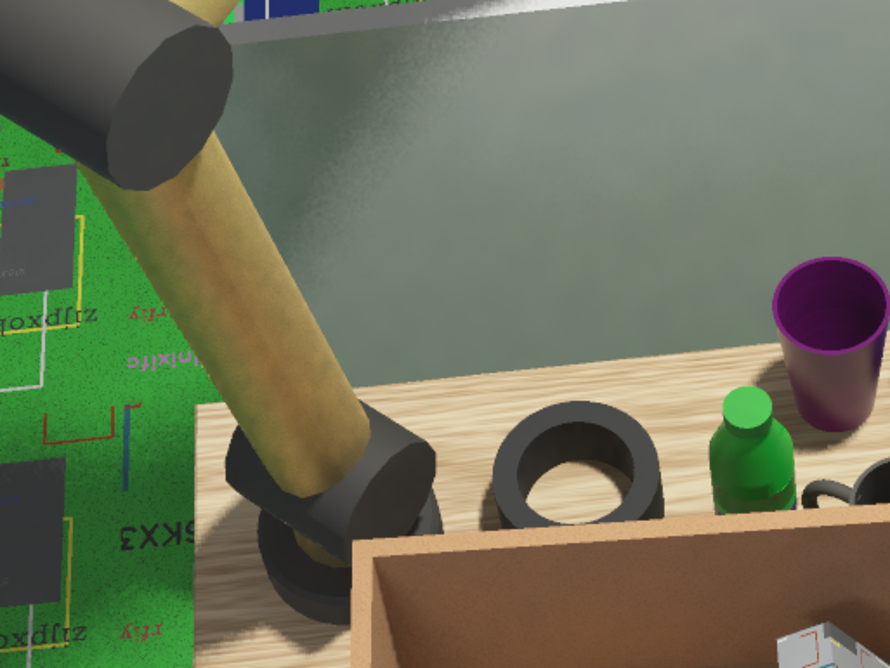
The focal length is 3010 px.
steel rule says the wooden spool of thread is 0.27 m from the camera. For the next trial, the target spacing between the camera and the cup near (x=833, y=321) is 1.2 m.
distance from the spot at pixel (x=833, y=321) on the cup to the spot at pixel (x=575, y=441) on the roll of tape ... 0.19 m
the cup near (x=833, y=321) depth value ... 1.98 m
